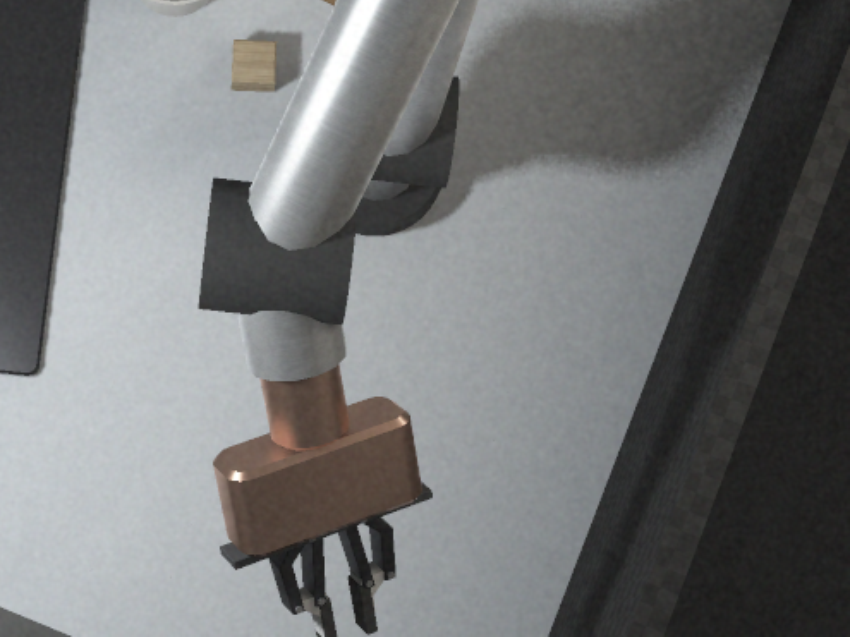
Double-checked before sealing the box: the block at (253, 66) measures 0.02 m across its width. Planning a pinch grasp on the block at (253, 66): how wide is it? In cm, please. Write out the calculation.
True size ≈ 2.0 cm (as stated)
No estimate is needed, so the answer is 2.0 cm.
